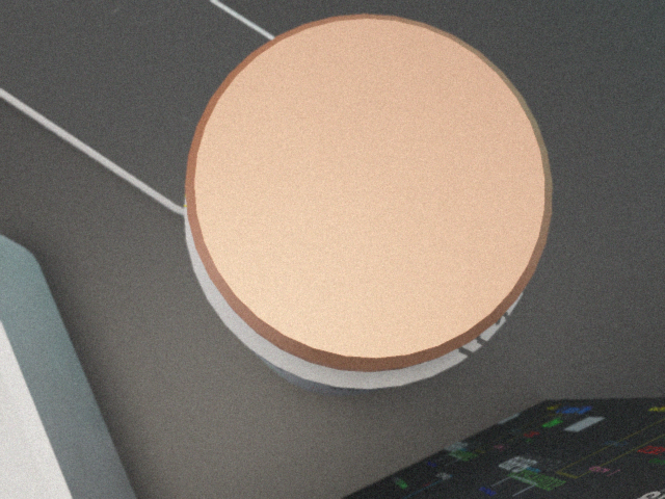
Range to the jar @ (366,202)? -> 14.4 cm
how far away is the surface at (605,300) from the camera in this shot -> 29.8 cm
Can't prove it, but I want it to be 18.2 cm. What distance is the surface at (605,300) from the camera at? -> 29.8 cm
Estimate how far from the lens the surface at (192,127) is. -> 29.7 cm
